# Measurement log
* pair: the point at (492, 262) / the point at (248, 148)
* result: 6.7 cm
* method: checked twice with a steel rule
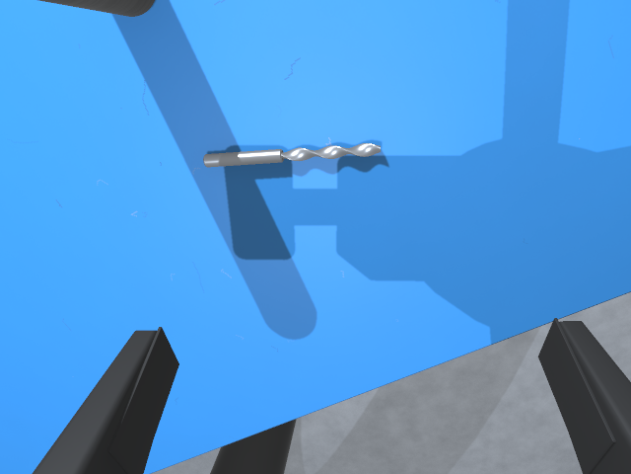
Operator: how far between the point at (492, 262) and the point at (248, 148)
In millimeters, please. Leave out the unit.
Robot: 67
